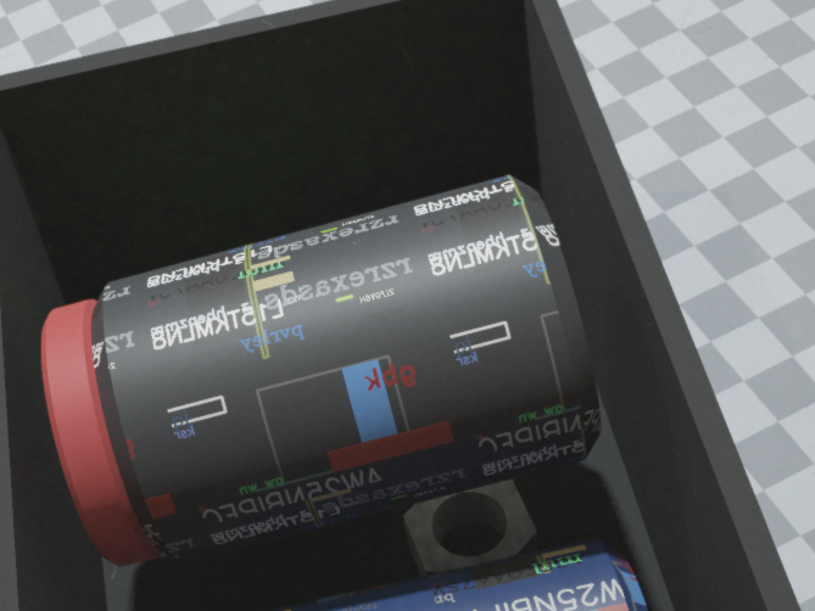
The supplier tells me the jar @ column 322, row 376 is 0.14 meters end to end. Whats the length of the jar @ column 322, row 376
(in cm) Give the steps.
Physical size ≈ 14.0 cm, as given
There's nothing to calculate: the length is 14.0 cm.
